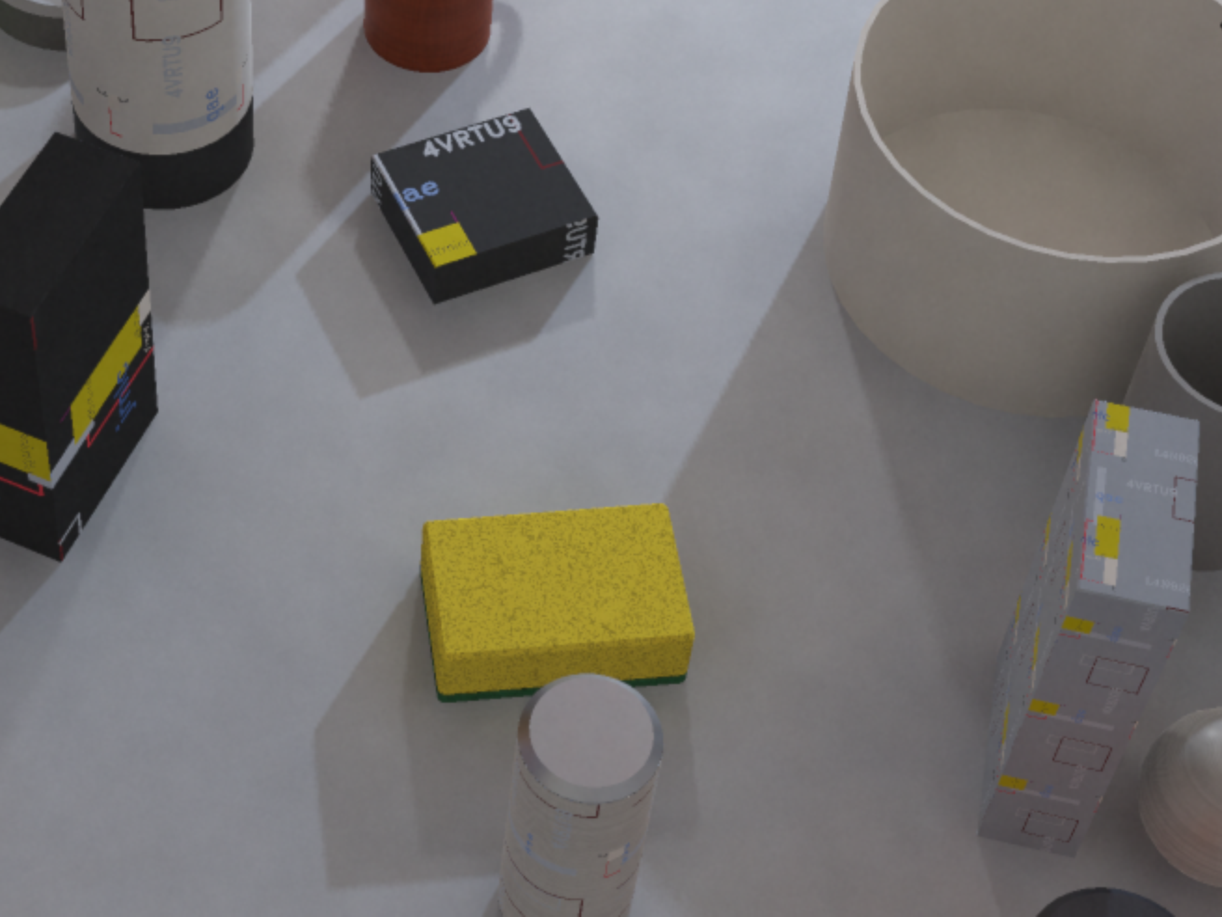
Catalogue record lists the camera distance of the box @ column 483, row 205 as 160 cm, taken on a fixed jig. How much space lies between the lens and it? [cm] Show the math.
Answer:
Distance from the camera: about 160.0 cm (from the question)
No estimate is needed, so the answer is 160.0 cm.
